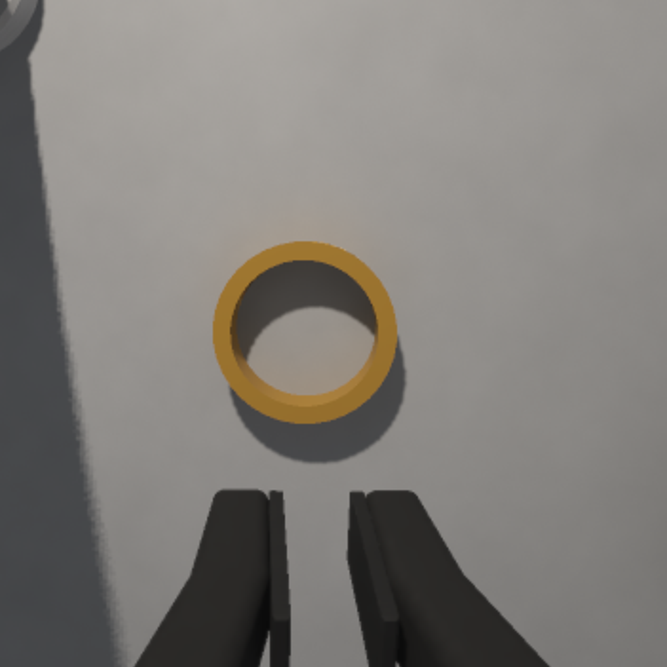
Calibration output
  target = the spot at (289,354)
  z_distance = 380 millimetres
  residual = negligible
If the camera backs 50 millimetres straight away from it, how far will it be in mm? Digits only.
430
